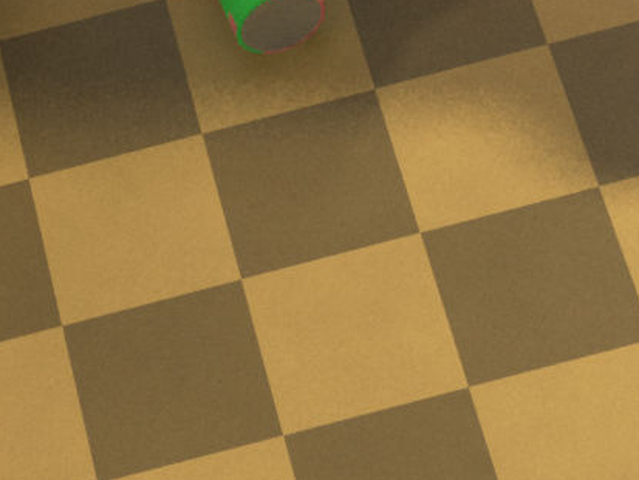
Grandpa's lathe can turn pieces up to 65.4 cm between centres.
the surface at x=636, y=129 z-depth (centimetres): 80.3
